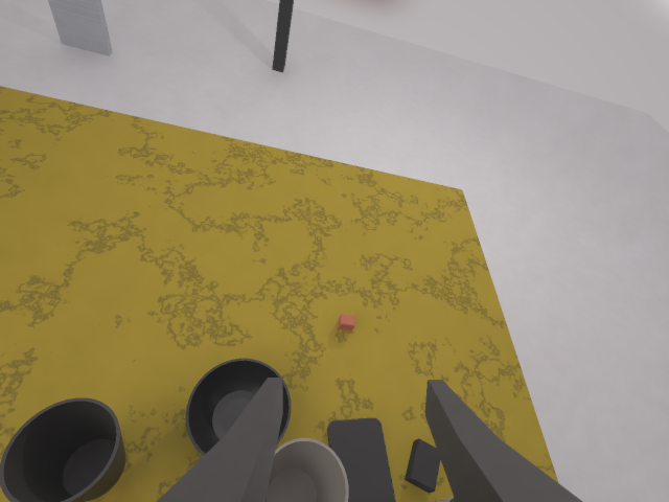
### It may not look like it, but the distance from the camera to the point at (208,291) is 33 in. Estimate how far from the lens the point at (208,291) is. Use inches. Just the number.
33

